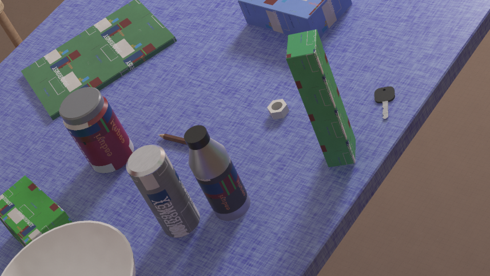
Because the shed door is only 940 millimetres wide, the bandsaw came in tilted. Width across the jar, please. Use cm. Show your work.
Depth ≈ 131.0 cm
Edges: (76, 143), (116, 117)
Span in the image = √((116 - 76)² + (143 - 117)²) = 48 px
Focal length ≈ 910 px
Real span = depth × span in the image / focal length = 131.0 × 48 / 910 = 6.9 cm
